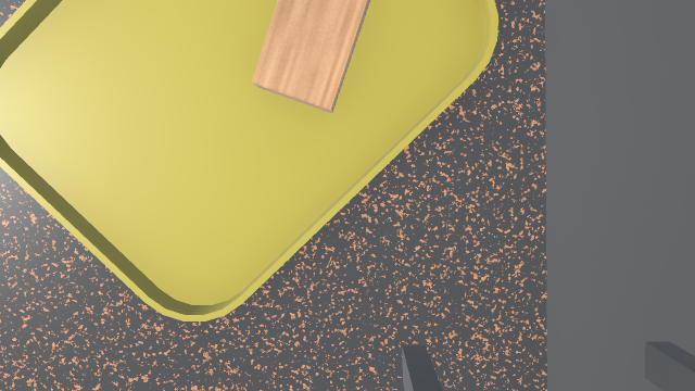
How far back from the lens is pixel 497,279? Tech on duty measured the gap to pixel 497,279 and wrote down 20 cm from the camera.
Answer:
20 cm.
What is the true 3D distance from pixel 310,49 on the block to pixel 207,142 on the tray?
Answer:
6 cm.
